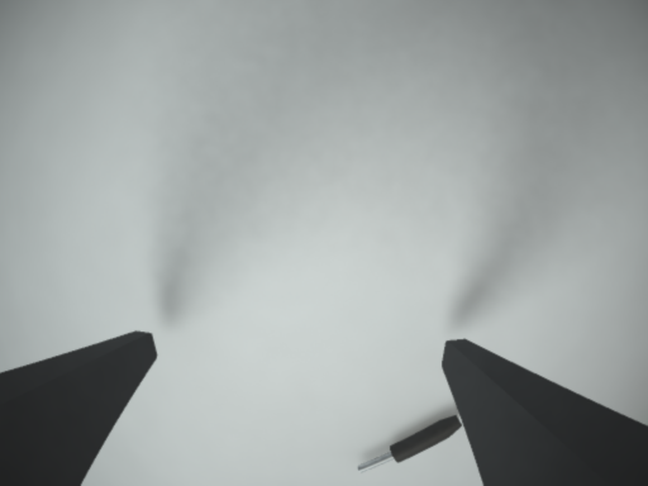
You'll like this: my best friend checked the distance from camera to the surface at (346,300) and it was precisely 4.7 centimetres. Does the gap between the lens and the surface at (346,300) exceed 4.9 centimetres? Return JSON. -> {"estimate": false}
